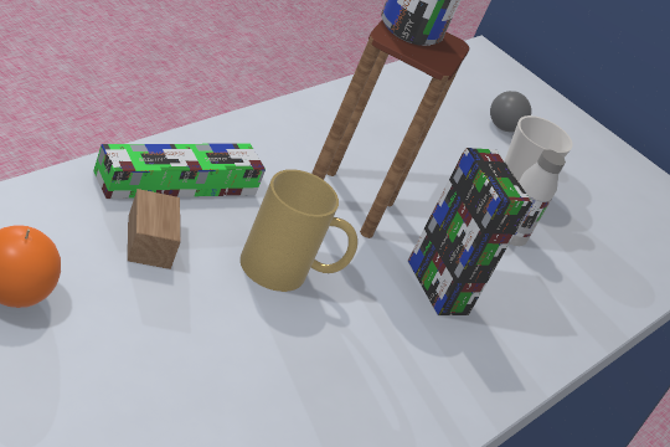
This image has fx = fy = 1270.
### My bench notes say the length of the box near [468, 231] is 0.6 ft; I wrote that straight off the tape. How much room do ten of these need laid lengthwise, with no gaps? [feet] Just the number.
6

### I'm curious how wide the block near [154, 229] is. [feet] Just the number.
0.2

